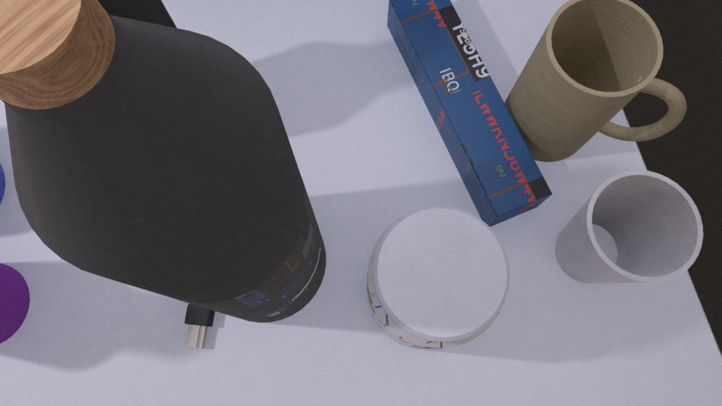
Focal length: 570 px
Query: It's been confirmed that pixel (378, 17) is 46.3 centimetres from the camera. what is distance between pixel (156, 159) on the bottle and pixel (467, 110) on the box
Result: Approx. 29 centimetres
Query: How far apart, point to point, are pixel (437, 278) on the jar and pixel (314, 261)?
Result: Approx. 7.5 centimetres
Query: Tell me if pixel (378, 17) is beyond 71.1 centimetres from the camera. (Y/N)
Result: N
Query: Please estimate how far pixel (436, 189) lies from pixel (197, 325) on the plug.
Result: Approx. 19.5 centimetres
